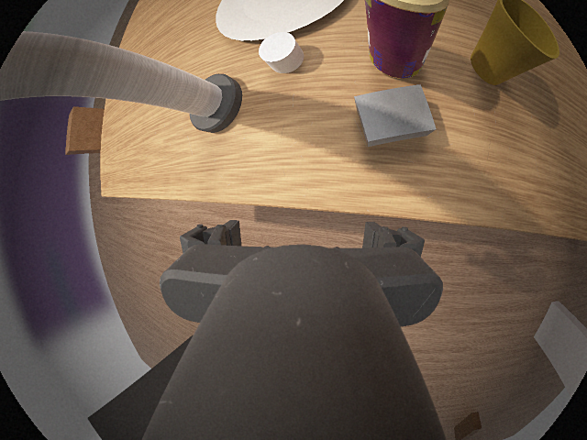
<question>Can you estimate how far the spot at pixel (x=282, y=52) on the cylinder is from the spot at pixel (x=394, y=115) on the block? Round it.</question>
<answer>14 cm or so.</answer>
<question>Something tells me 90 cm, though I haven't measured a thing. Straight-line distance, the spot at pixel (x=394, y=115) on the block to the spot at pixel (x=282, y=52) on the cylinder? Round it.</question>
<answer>About 14 cm apart.</answer>
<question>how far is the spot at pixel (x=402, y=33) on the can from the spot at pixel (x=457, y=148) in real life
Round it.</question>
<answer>My estimate is 14 cm.</answer>
